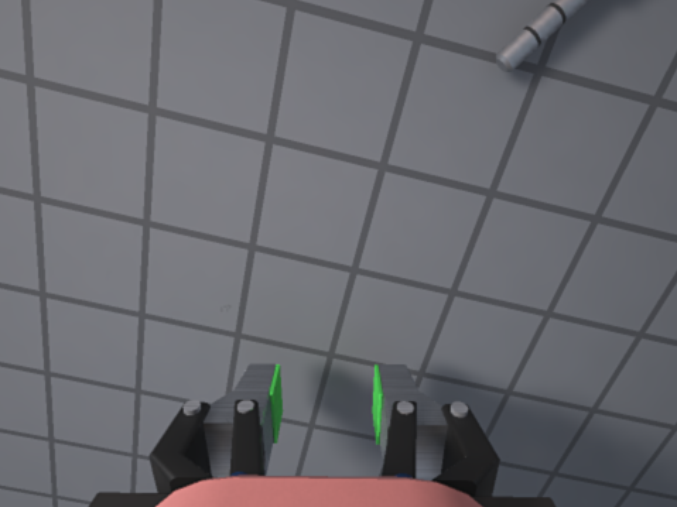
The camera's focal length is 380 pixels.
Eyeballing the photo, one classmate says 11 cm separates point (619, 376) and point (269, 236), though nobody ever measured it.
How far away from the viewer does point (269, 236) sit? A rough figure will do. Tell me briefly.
Close to 13 cm.
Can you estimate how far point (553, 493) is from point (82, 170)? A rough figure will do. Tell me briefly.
Somewhere around 23 cm.
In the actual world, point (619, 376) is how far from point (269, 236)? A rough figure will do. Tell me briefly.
Approximately 14 cm.
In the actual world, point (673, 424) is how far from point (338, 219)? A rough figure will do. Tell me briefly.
16 cm
